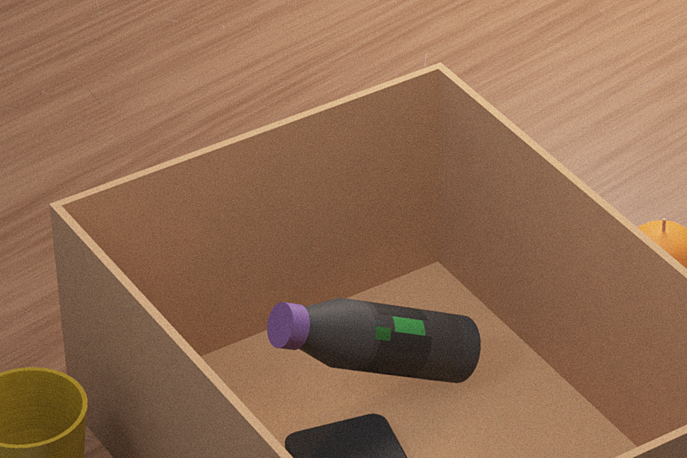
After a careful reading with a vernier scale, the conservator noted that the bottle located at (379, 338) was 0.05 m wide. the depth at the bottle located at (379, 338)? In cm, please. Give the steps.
True size: about 5.0 cm, as given
Opposite edges: (369, 372), (378, 303)
Apparent size = sqrt((378 - 369)^2 + (372 - 303)^2) = 70 px
Focal length: about 2730 px
Depth = focal length * true size / apparent size = 2730 * 5.0 / 70 = 195.0 cm
